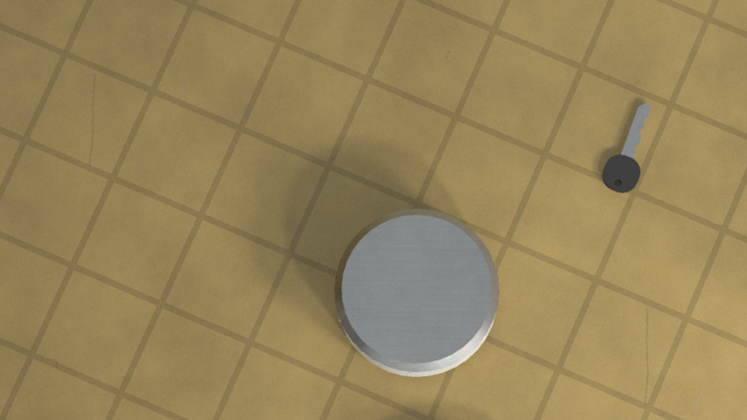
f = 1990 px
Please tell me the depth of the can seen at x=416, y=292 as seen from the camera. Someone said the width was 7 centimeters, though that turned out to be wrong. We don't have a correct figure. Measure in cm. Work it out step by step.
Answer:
True size ≈ 8.4 cm
Edges: (334, 292), (498, 292)
Size in the image = 498 - 334 = 164 px
Depth = focal length × true size / size in the image = 1990 × 8.4 / 164 = 101.9 cm
